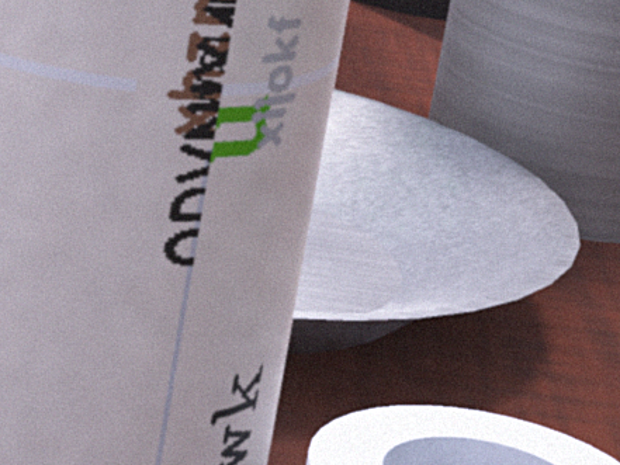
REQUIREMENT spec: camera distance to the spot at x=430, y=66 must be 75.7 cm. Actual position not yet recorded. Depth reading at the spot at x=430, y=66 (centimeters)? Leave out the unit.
72

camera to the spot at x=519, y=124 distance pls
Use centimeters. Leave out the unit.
60.9

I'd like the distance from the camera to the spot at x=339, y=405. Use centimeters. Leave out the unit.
50.5

